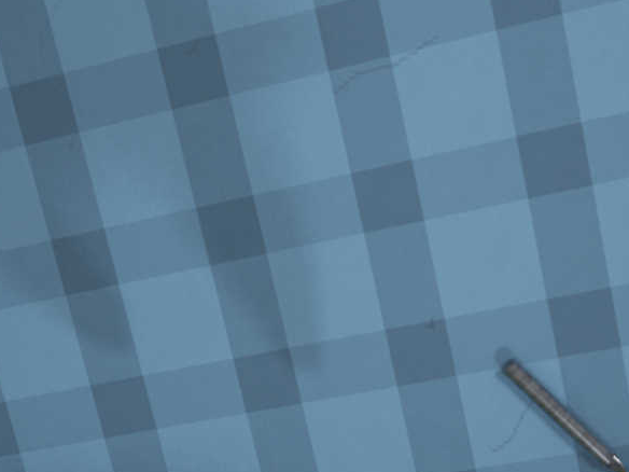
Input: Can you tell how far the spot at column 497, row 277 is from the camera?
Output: 14.9 cm
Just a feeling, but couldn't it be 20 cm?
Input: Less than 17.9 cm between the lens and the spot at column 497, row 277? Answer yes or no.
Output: yes
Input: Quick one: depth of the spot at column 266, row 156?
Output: 15.1 cm
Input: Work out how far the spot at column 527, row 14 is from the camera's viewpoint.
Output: 14.2 cm
